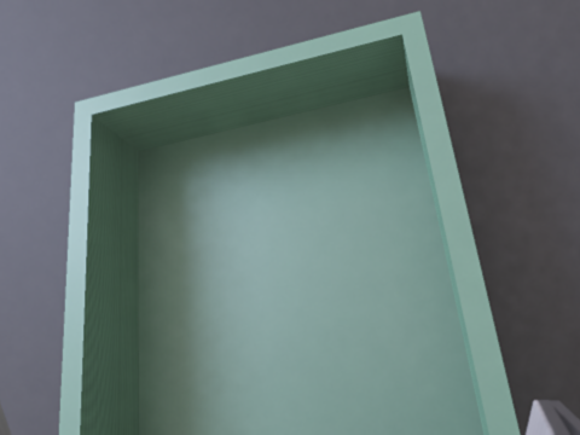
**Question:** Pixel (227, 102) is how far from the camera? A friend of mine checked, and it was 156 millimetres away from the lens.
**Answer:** 156 millimetres.

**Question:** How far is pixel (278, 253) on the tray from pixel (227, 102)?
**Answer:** About 47 millimetres.

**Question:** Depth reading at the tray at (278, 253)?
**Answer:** About 152 millimetres.

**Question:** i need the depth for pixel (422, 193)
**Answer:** About 146 millimetres.

